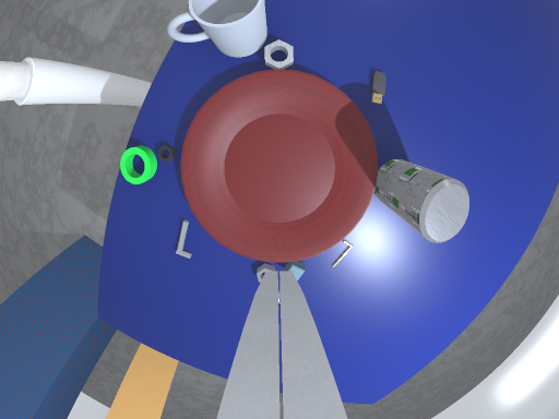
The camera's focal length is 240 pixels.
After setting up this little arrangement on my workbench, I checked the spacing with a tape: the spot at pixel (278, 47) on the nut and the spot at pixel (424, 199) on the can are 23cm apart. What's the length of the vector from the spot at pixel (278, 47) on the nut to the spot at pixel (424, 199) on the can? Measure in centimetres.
23

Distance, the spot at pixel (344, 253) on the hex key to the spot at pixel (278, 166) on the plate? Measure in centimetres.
16

